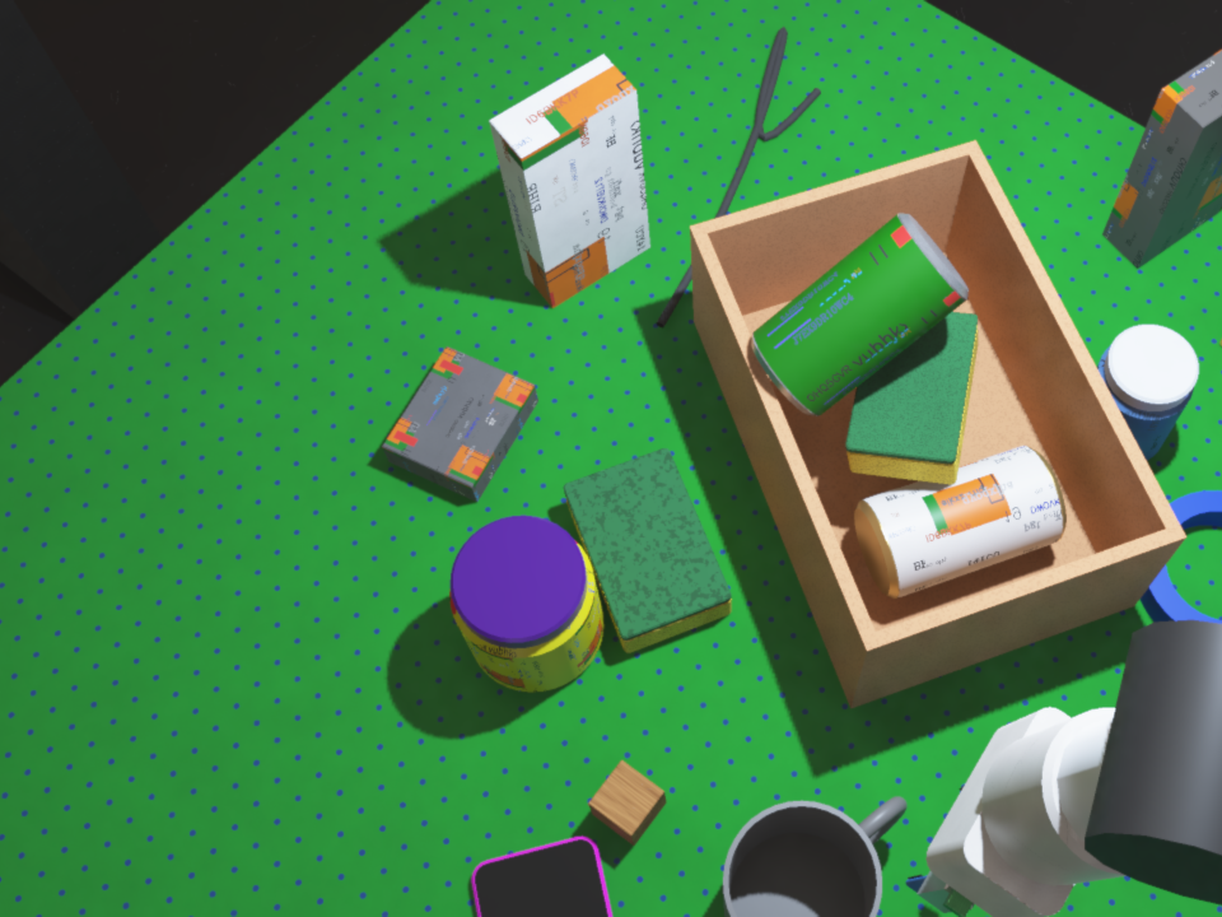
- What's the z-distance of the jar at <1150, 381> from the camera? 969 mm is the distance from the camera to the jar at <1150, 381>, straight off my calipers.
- 969 mm
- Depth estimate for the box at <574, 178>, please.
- 991 mm
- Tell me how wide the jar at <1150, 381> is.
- 61 mm
